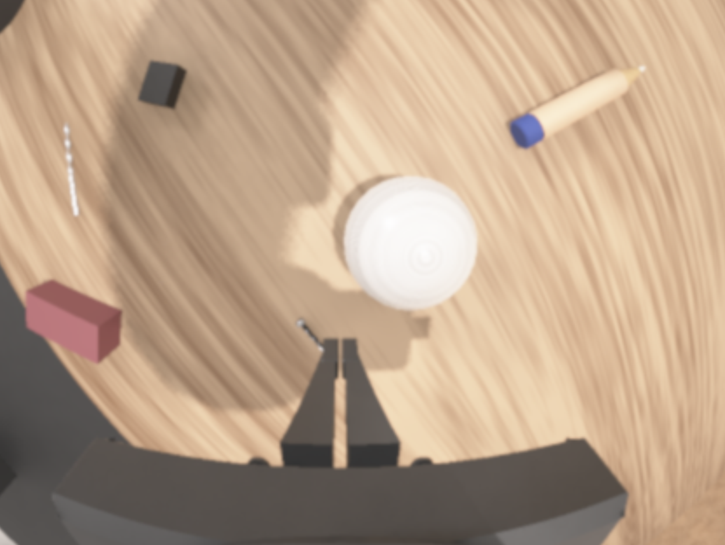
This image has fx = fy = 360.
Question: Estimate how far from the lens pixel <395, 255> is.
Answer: 12.7 centimeters.

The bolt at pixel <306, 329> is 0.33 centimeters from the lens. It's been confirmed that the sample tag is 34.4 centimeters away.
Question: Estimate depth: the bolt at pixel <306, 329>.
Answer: It looks closer to 18.7 centimeters, so I'd double-check that 0.33 centimeters.

